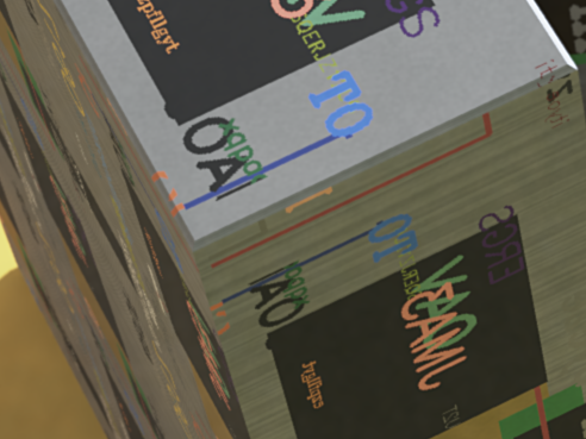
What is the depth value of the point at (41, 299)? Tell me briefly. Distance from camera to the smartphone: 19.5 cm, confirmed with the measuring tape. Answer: The scene depth at the point at (41, 299) is 80.2 cm.
